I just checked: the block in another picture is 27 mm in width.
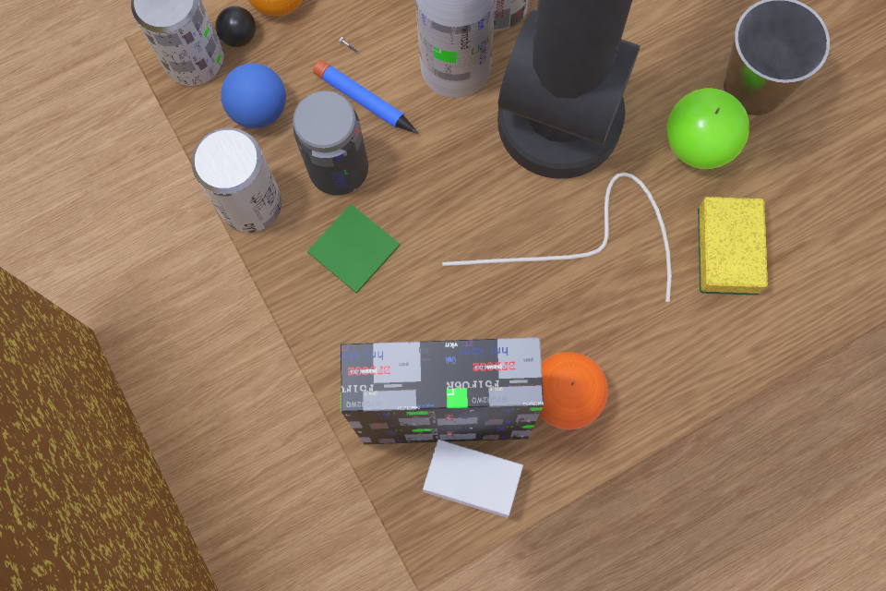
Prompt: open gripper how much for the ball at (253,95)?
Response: 65 mm.

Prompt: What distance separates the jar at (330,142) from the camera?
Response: 983 mm.

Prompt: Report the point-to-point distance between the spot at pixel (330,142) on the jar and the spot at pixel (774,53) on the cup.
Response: 482 mm.

